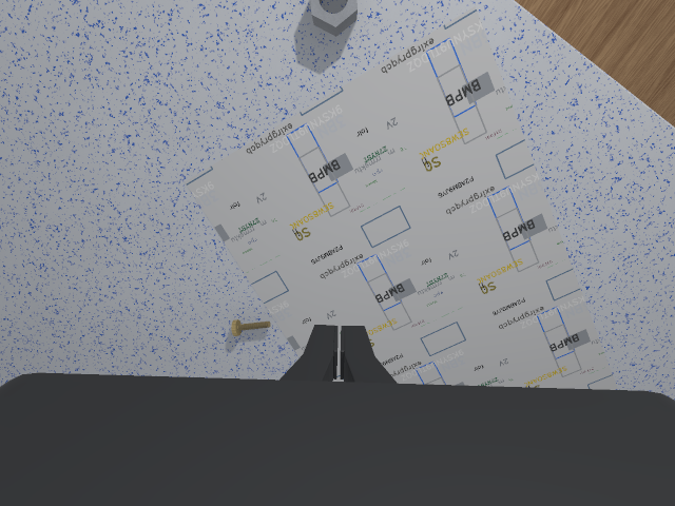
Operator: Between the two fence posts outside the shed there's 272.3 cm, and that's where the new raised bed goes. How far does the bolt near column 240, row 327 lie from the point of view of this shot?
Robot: approximately 23.4 cm
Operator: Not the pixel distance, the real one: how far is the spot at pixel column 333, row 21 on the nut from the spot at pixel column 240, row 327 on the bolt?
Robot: approximately 20.5 cm
